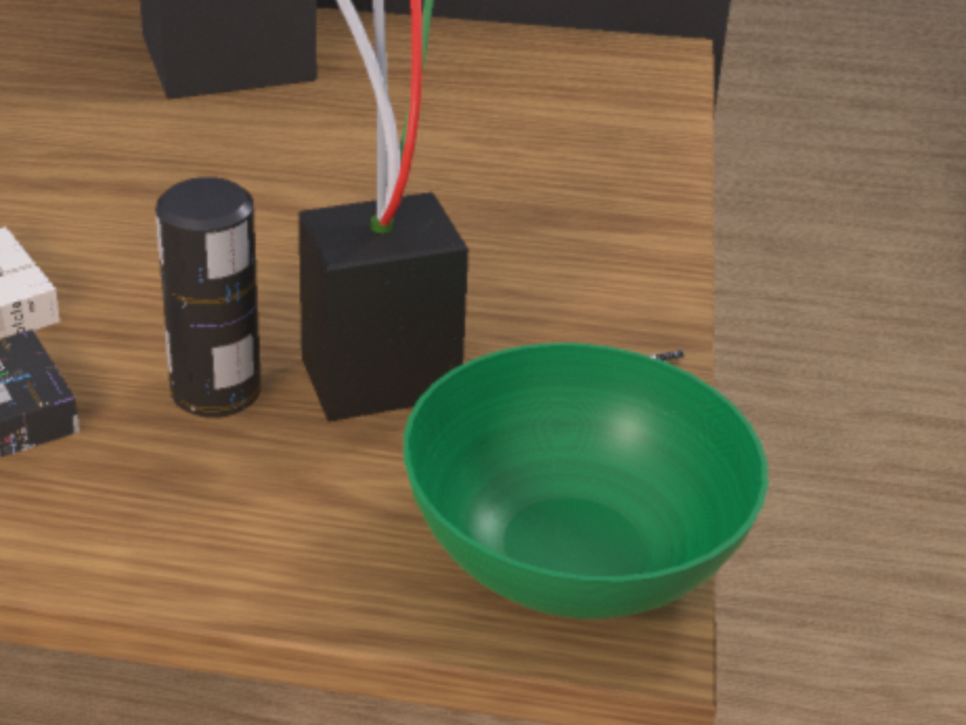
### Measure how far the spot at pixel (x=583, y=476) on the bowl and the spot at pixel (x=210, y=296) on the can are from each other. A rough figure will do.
22 cm

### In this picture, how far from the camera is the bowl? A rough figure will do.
84 cm

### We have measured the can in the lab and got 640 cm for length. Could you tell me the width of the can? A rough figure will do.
5 cm

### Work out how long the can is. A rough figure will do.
It looks closer to 14 cm, so I'd double-check that 640 cm.

